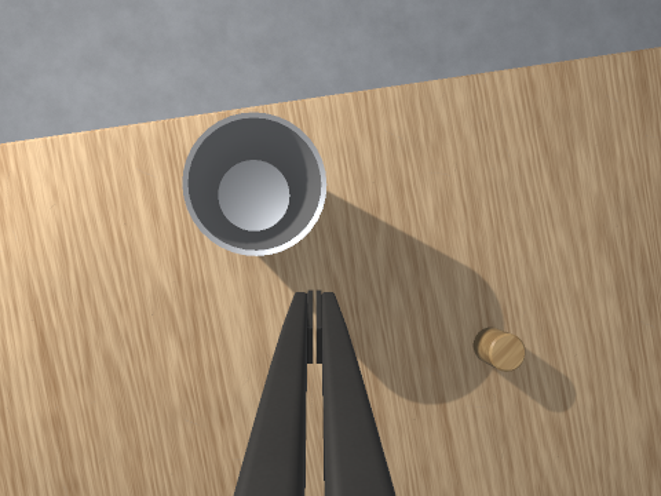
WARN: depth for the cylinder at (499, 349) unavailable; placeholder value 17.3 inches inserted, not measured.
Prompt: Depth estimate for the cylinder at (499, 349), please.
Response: Around 15.1 inches

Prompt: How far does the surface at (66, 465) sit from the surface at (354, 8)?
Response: Around 38.5 inches

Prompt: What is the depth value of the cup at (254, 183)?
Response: Around 15.1 inches

